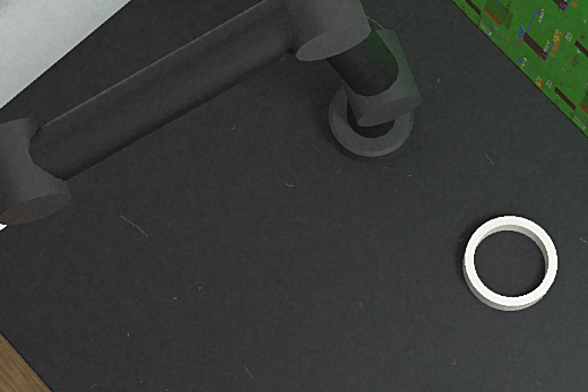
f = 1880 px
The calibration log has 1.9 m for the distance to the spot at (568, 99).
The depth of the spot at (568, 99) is 1.9 m.
